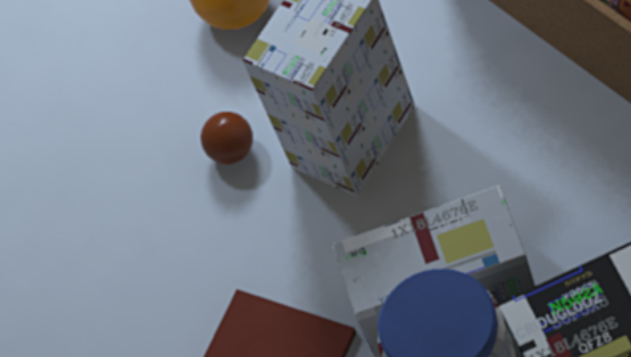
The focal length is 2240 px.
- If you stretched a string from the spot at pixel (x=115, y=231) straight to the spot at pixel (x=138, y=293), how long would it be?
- 0.06 m
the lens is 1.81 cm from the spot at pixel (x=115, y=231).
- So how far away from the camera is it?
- 1.81 cm can't be right. It looks like about 1.81 m.
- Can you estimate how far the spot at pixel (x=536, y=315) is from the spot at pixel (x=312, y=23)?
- 0.27 m
